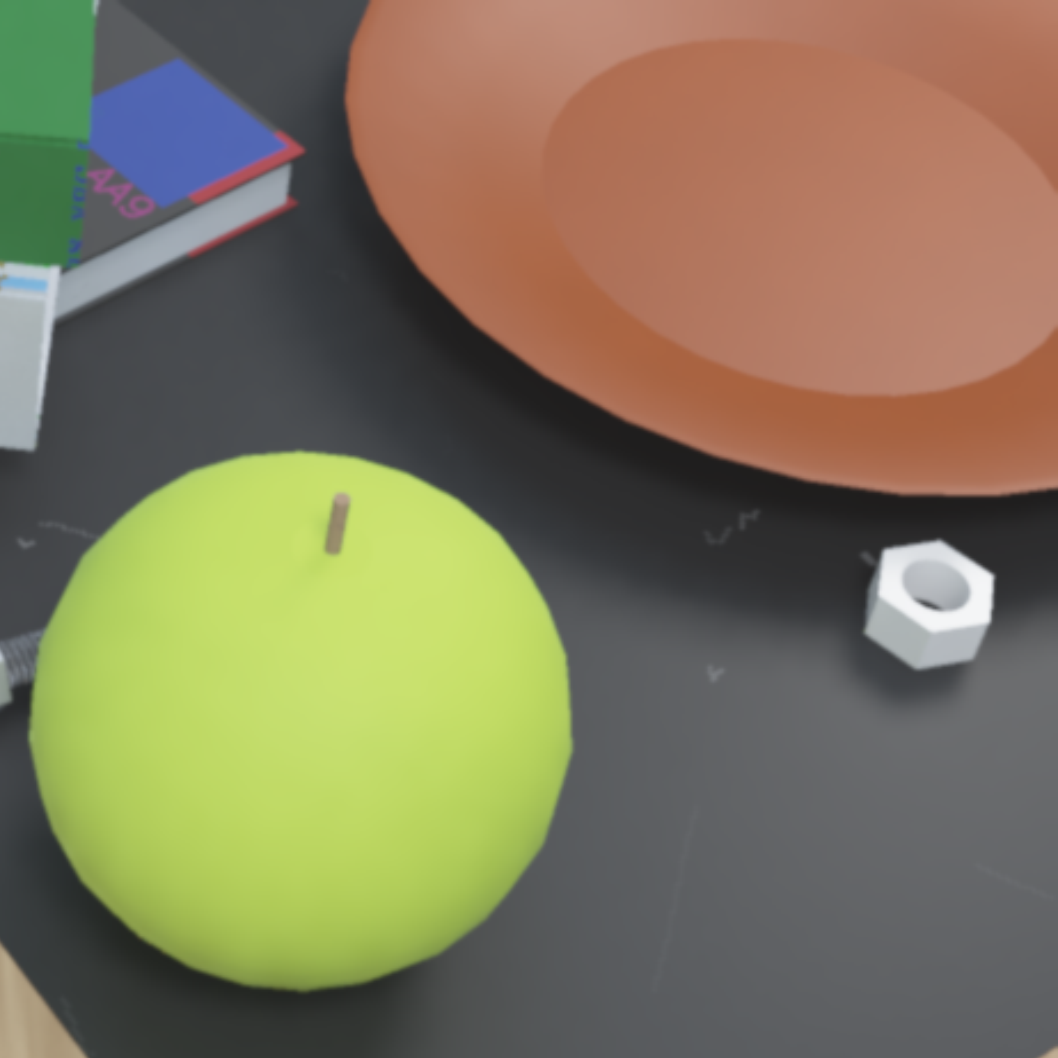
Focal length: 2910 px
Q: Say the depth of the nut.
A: 50 centimeters.
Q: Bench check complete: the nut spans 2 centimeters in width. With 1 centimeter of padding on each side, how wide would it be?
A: 4 centimeters.
